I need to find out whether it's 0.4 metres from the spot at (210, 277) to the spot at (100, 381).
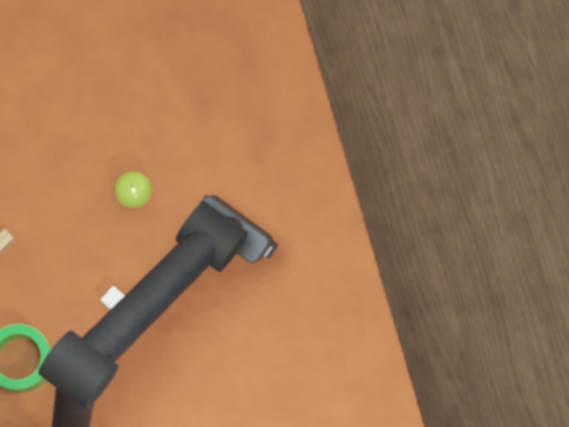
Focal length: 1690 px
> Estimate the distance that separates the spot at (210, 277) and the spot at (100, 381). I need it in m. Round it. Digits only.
0.7
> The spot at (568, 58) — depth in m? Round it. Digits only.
3.7
